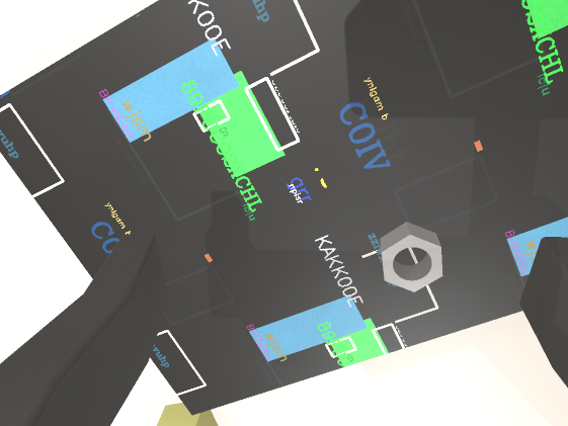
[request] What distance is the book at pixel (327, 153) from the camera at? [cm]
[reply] That's 16.2 centimetres.
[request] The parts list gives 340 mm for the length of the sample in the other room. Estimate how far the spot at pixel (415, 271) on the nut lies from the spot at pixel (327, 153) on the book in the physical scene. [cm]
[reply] Approximately 5.2 centimetres.
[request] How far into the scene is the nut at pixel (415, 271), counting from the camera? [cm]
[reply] I'd say 17.1 centimetres.
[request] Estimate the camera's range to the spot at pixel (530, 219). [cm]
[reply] That's 16.3 centimetres.
